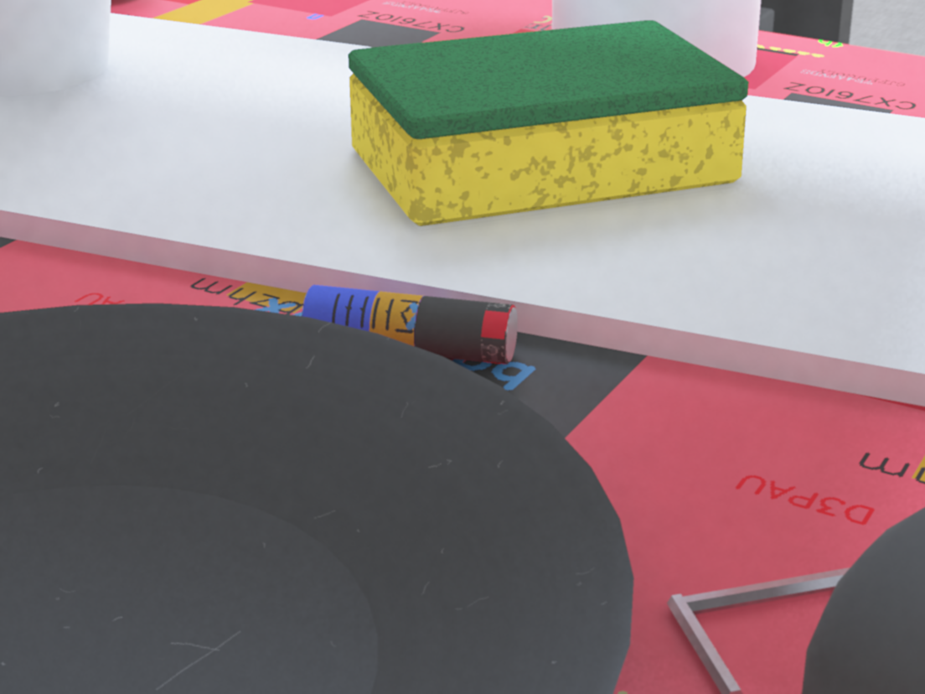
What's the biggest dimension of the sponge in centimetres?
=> 11.5
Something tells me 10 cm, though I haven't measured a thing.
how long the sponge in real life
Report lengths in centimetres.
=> 11.5
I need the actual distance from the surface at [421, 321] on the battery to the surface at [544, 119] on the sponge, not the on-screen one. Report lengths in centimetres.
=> 8.2
